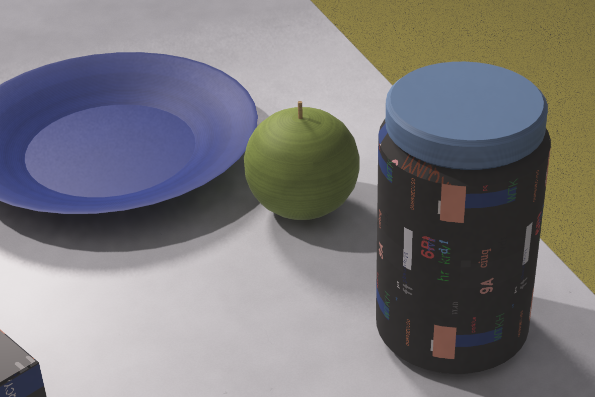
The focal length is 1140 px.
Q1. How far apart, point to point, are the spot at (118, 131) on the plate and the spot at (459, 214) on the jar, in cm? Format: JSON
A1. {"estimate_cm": 31.1}

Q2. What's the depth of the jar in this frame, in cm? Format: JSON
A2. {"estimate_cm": 49.2}

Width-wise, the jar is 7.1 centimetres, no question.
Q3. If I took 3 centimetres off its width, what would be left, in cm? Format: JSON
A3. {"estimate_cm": 4.1}

